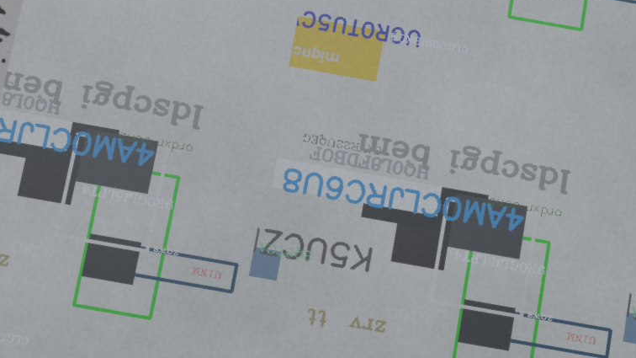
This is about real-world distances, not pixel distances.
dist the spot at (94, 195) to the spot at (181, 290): 0.025 m.
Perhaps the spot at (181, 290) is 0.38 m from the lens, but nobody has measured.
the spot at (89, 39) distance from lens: 0.422 m.
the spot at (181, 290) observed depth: 0.408 m.
